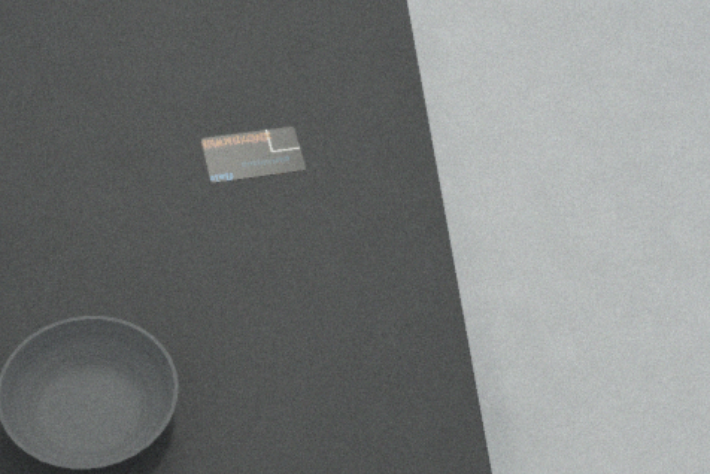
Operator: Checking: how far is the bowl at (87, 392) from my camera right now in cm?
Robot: It's about 119.4 centimeters away.
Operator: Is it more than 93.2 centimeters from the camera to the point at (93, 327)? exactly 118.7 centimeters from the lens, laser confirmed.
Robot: yes
